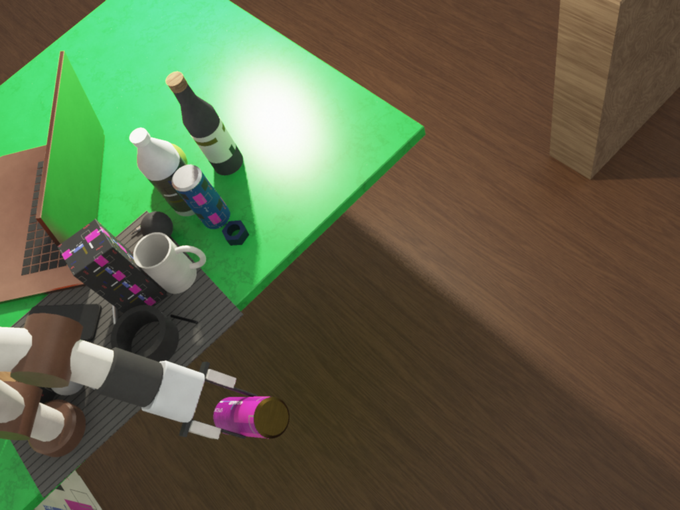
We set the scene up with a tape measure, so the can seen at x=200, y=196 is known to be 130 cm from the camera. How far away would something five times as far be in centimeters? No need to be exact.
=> 650 cm
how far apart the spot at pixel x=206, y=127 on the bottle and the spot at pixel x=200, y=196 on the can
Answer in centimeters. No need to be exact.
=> ~15 cm
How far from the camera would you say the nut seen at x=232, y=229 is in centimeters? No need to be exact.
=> ~138 cm
